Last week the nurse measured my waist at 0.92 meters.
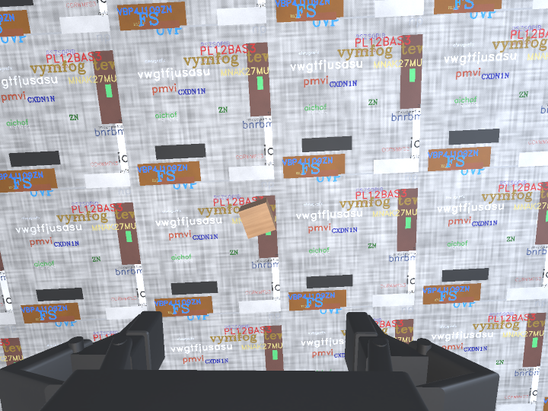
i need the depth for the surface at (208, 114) Around 0.427 meters.
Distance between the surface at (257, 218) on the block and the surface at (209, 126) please Around 0.127 meters.
